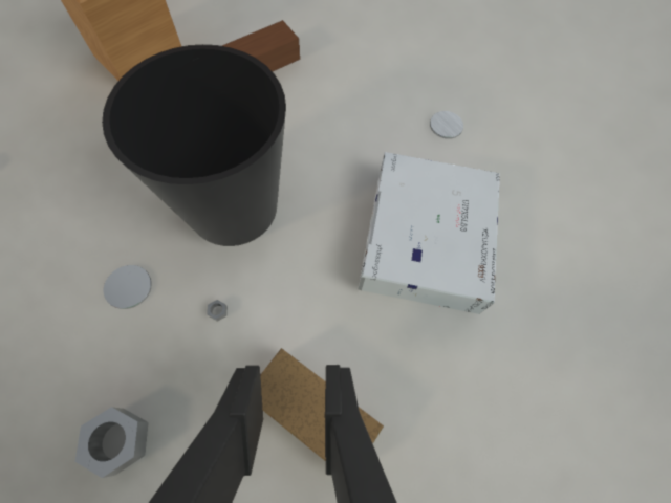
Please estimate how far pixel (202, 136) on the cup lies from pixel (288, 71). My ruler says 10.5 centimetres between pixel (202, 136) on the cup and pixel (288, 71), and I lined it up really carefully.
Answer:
10.5 centimetres
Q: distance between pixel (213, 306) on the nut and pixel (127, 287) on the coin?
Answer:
5 centimetres
